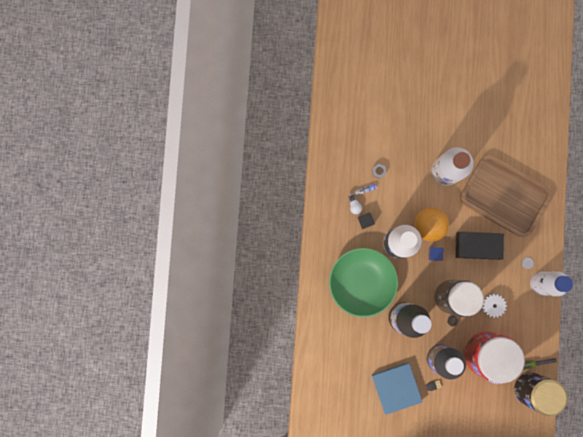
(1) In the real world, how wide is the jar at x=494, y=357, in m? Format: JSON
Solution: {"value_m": 0.09}
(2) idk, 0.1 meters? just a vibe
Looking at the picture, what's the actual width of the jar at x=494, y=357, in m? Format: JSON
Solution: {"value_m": 0.09}
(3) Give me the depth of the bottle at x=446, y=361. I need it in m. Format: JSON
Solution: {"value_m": 1.46}
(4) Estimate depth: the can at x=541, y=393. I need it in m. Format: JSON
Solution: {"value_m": 1.45}
